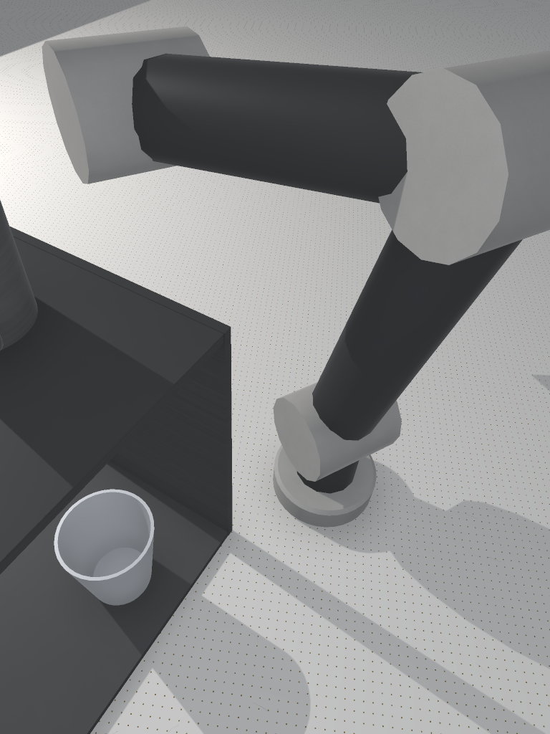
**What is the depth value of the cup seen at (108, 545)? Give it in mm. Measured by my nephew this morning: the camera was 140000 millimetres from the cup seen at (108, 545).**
That 140000 millimetres doesn't fit this picture. I'd estimate 554 millimetres.

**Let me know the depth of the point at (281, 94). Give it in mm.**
Around 299 millimetres.

